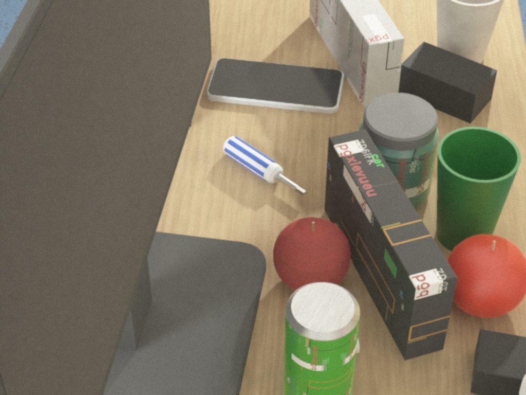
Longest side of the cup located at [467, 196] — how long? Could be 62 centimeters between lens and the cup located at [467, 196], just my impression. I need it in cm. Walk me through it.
Distance ≈ 93.8 cm
Opposite edges: (477, 234), (479, 127)
Span in pixels = √((479 - 477)² + (234 - 127)²) = 107 px
Focal length ≈ 1060 px
True span = distance × span in pixels / focal length = 93.8 × 107 / 1060 = 9.5 cm
